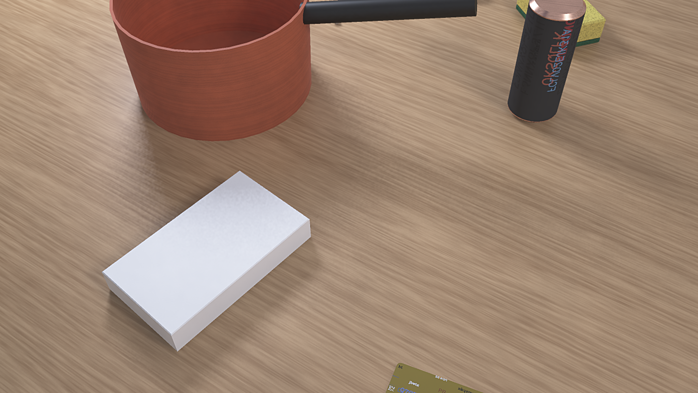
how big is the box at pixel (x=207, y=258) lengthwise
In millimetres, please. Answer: About 158 millimetres.
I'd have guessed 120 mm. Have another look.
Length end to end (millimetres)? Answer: I make the box at pixel (x=207, y=258) about 158 millimetres.
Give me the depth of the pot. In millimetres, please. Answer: I'd say 660 millimetres.
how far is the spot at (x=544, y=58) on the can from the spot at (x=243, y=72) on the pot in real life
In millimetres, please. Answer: About 291 millimetres apart.
